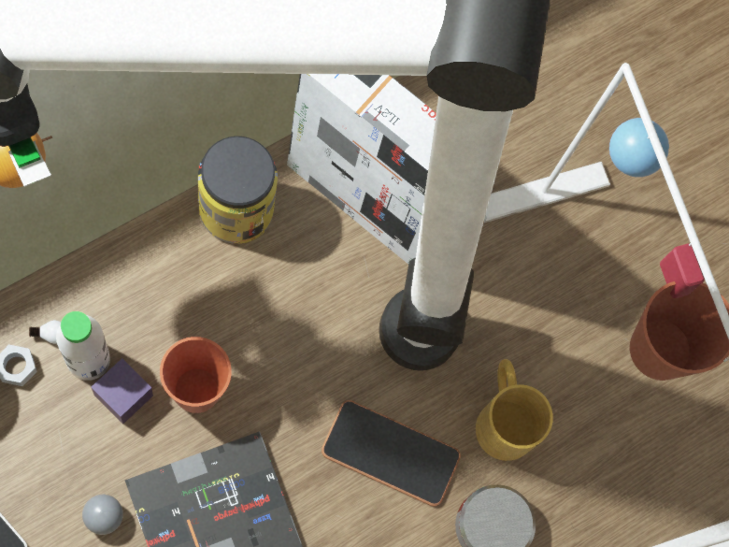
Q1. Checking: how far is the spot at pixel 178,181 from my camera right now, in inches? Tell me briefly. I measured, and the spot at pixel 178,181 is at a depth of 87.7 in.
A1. From what you told me, 87.7 in.

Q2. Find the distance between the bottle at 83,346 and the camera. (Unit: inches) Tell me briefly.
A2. 58.3 in.

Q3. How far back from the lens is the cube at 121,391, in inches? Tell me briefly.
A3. That's 61.1 in.

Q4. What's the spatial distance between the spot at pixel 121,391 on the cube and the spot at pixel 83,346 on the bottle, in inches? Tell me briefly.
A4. Straight line: 3.6 in.

